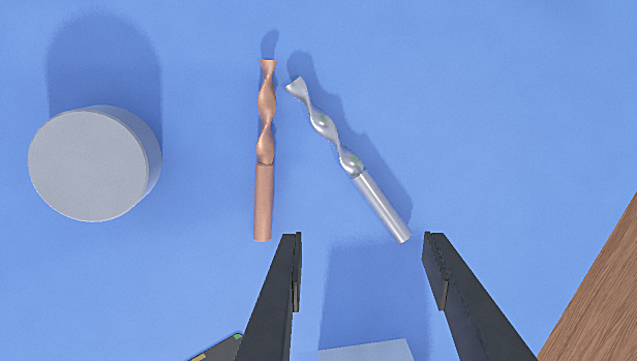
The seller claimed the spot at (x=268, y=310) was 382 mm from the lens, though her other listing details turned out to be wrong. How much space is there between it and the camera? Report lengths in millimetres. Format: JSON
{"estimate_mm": 79}
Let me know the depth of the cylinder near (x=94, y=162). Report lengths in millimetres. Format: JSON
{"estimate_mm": 197}
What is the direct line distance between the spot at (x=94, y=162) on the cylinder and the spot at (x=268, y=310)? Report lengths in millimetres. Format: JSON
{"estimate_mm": 153}
